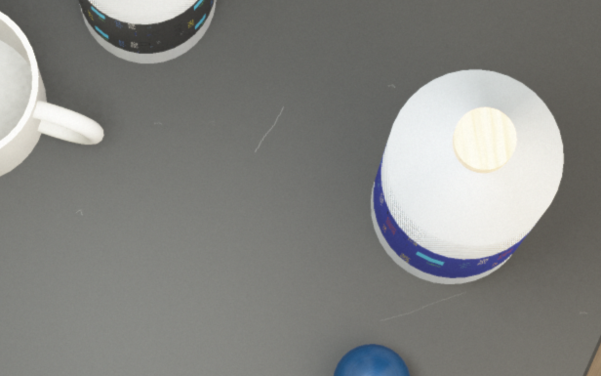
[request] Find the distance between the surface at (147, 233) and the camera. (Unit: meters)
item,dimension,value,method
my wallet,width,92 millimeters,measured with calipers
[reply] 2.32 m
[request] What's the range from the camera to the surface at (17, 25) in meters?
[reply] 2.22 m
